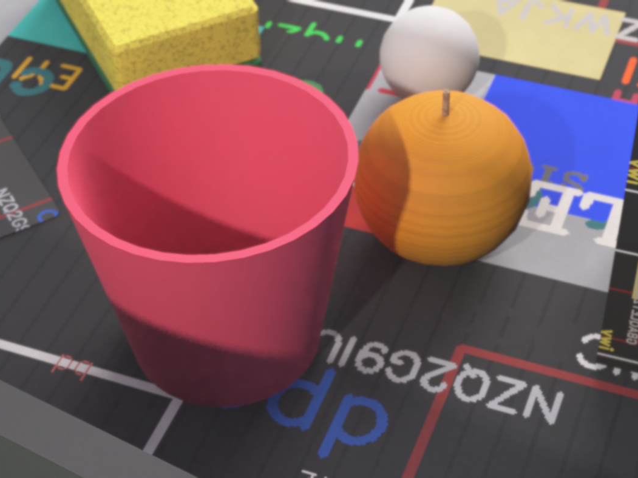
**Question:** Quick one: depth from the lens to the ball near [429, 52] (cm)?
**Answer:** 54.6 cm

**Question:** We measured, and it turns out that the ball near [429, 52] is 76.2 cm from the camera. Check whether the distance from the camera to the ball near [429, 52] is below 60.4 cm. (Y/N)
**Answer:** N

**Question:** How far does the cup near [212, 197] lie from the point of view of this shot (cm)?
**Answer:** 68.3 cm

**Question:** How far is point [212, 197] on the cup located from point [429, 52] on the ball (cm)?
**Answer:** 15.8 cm

